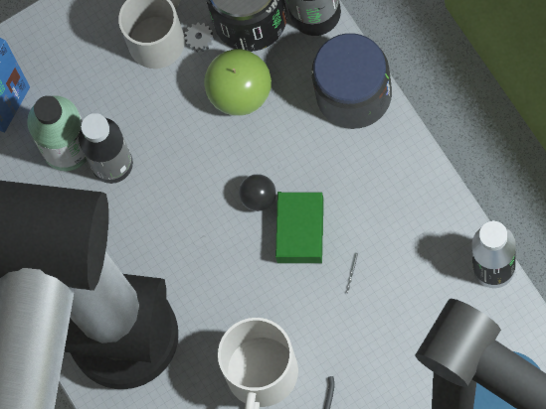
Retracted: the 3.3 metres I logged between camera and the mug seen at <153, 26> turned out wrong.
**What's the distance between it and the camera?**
3.17 metres

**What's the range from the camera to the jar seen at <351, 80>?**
3.03 metres

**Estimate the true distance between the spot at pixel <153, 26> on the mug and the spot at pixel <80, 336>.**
0.43 metres

